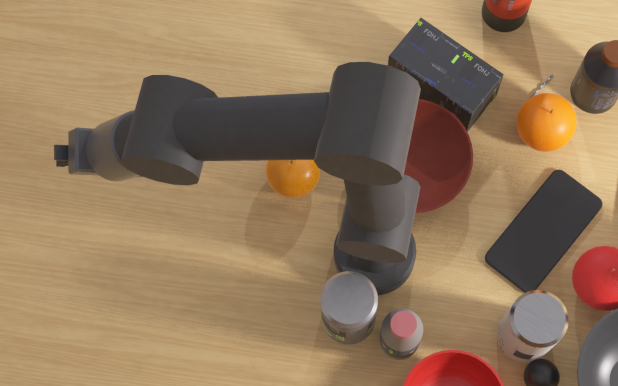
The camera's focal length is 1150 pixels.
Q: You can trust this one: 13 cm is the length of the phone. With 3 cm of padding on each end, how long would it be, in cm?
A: 19 cm.
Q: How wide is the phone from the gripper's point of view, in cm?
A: About 6 cm.
